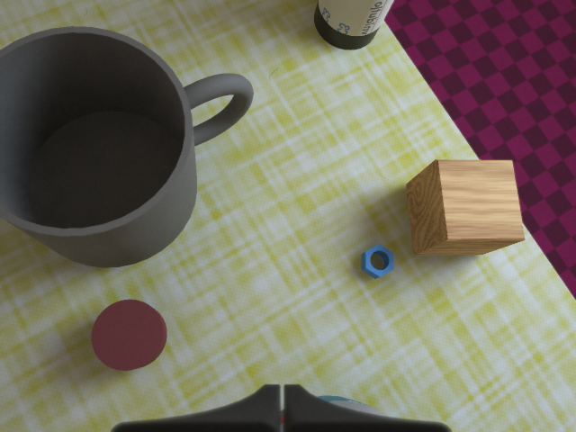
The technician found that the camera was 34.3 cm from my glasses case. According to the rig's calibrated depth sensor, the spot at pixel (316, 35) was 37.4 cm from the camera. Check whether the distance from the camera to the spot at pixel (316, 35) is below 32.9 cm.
No.
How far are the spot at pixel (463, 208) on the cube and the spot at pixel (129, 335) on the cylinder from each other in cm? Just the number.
20.7
